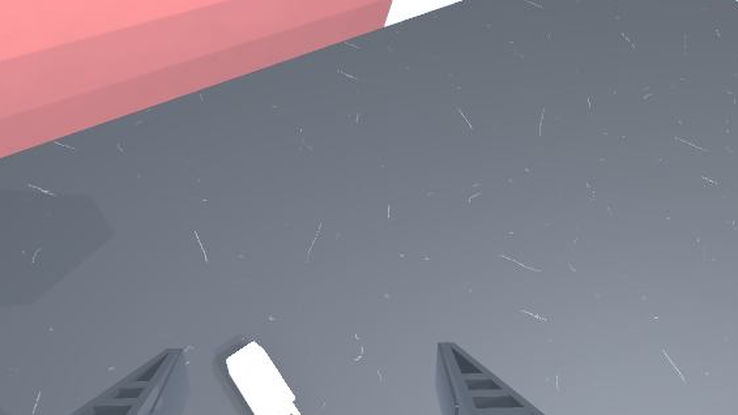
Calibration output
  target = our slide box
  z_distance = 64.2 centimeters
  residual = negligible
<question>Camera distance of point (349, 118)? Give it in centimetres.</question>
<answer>31.8</answer>
